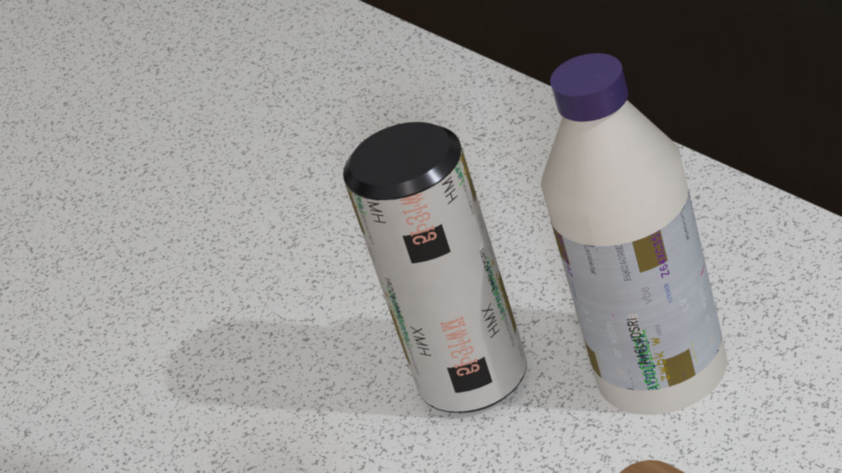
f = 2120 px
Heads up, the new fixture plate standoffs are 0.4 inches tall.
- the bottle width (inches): 2.3
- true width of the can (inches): 2
